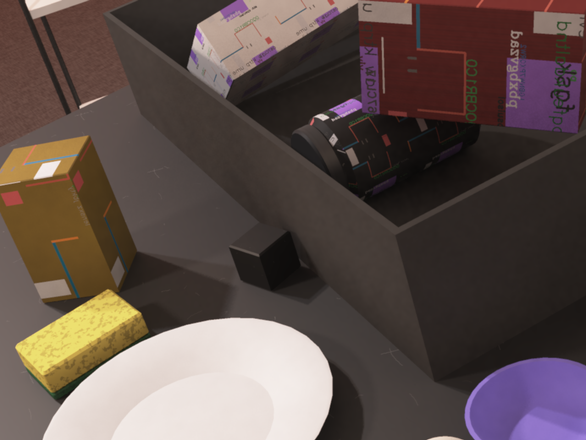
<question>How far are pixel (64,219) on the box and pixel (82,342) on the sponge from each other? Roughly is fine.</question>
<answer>11 centimeters</answer>
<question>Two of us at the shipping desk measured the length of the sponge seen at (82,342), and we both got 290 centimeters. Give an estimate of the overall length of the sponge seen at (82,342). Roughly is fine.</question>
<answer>Roughly 9 centimeters. The 290 centimeters figure must have the wrong number or unit.</answer>
